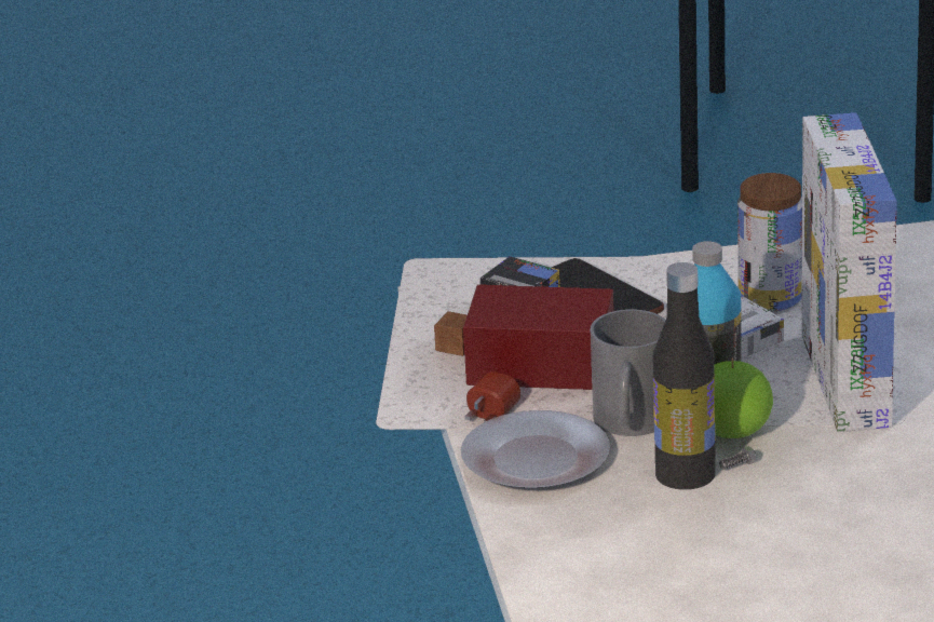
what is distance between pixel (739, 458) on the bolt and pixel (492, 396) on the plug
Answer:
0.9 ft.
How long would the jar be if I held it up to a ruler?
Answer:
0.5 ft.
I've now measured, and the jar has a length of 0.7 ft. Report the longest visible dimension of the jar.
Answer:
0.7 ft.
